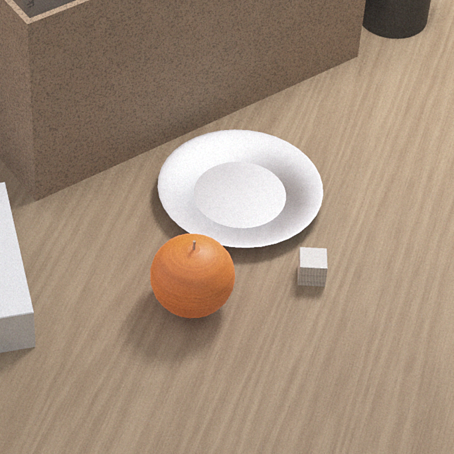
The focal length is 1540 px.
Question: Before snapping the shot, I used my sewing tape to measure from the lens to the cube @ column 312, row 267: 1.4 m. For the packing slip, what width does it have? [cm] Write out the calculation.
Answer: Depth = 140.0 cm, as given
Edge pixels: (297, 266), (326, 267)
Size in pixels = sqrt((326 - 297)**2 + (267 - 266)**2) = 29 px
Physical size = depth * size in pixels / focal length = 140.0 * 29 / 1540 = 2.6 cm
